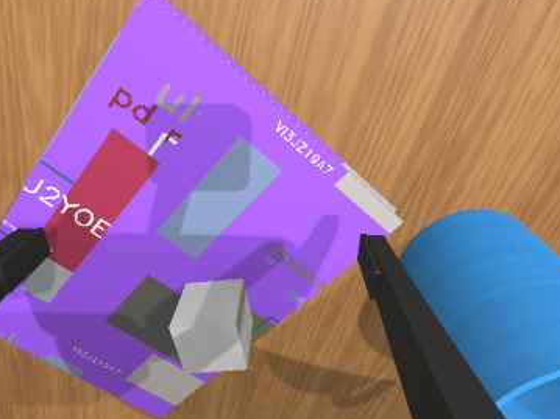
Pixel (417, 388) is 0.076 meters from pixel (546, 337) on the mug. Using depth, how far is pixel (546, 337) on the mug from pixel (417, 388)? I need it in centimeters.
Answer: 7.6 centimetres
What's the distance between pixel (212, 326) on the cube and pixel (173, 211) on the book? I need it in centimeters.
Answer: about 6.5 centimetres
